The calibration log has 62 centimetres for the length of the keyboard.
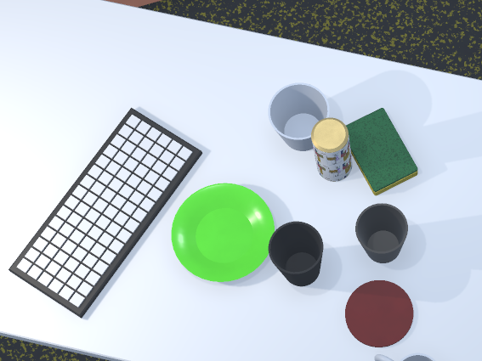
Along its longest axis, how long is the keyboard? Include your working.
True span ≈ 62.0 cm (from the question)
So the length is 62.0 cm.
